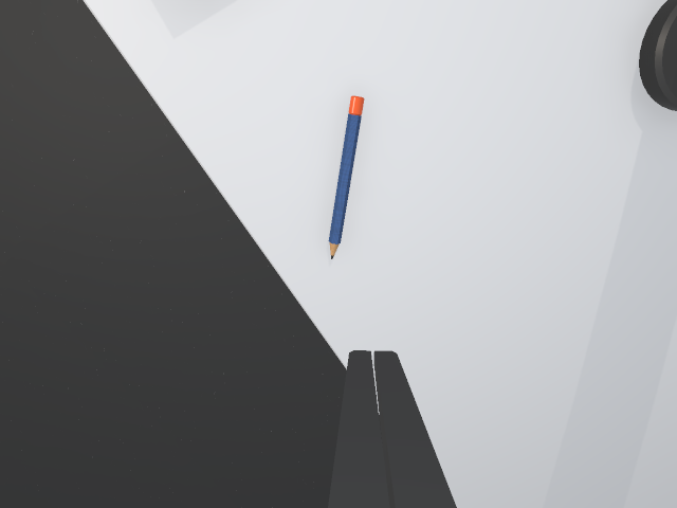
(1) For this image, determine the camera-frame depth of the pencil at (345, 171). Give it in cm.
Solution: 33.6cm.
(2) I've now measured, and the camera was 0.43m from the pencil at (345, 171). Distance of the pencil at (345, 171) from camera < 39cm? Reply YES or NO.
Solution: NO.
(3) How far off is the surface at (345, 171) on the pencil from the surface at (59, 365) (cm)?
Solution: 160cm.
